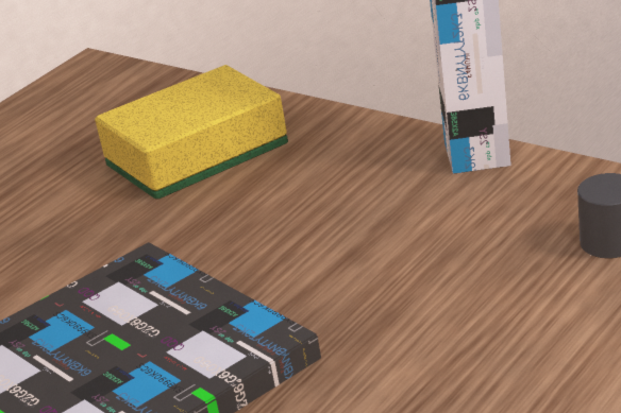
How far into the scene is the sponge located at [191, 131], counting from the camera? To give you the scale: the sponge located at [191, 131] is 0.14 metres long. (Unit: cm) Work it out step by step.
True size = 14.0 cm (given)
Opposite edges: (108, 165), (279, 96)
Apparent size = sqrt((279 - 108)^2 + (165 - 96)^2) = 184 px
Focal length: about 1610 px
Depth = focal length * true size / apparent size = 1610 * 14.0 / 184 = 122.5 cm
